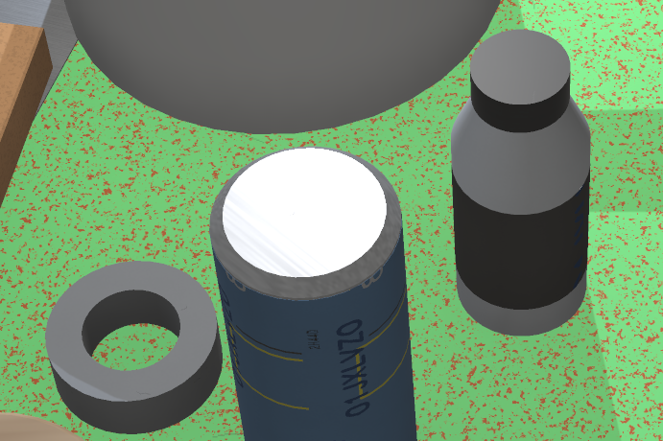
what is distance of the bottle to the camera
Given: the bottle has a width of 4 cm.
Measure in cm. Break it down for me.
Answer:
Physical size ≈ 4.0 cm (from the question)
Opposite edges: (452, 183), (589, 183)
Size in pixels = 589 − 452 = 137 px
Focal length ≈ 2470 px
Distance from the camera = focal length × physical size ÷ size in pixels = 2470 × 4.0 ÷ 137 = 72.1 cm
